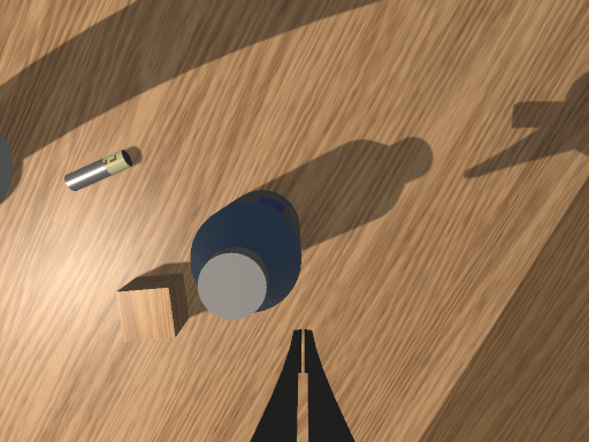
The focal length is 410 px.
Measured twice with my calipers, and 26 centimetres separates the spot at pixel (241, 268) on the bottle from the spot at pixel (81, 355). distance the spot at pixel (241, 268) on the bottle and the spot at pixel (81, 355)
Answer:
It's 26 centimetres.
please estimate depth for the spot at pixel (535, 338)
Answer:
That's 123.6 centimetres.
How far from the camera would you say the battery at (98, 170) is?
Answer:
32.1 centimetres.
